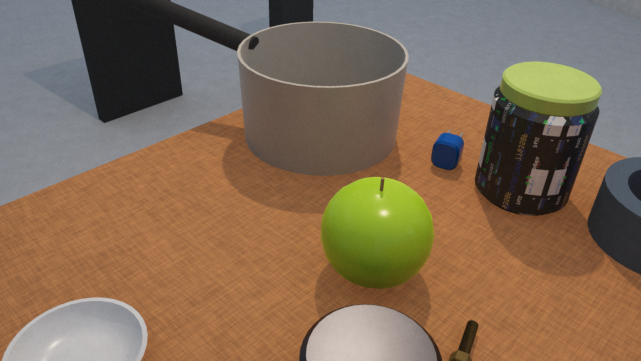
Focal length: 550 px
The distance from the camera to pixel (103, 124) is 2.45 m.
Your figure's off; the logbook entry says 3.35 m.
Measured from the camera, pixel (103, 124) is 3.35 m away.
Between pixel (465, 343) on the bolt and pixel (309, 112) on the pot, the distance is 0.33 m.
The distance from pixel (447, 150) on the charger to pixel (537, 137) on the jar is 0.15 m.
